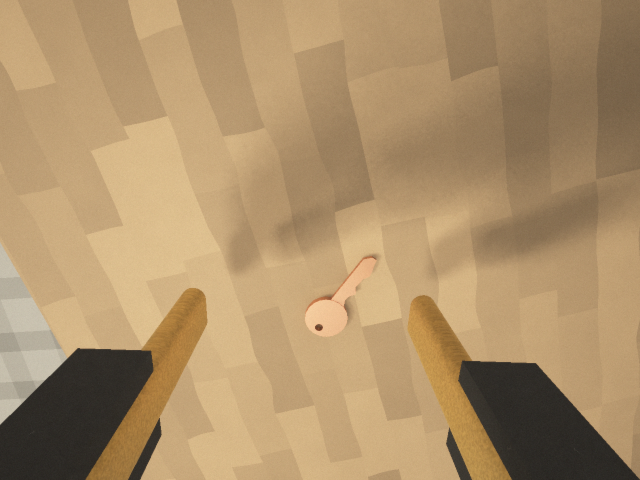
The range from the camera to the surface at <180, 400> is 7.9 inches.
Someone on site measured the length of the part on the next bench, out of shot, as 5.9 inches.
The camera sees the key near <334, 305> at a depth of 7 inches.
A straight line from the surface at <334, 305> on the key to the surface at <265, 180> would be 2.7 inches long.
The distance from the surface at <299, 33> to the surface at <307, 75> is 0.6 inches.
